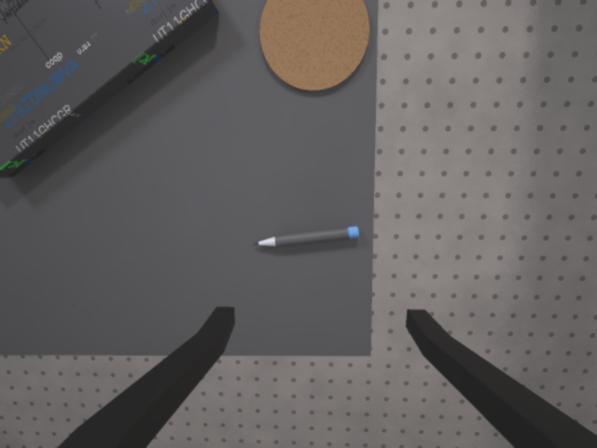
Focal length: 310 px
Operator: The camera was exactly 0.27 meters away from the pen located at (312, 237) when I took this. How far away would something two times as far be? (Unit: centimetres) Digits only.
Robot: 54
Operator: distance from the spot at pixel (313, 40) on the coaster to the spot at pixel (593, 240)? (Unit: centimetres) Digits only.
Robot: 29
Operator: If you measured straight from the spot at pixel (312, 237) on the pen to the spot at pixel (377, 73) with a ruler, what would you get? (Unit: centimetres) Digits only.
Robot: 14.3
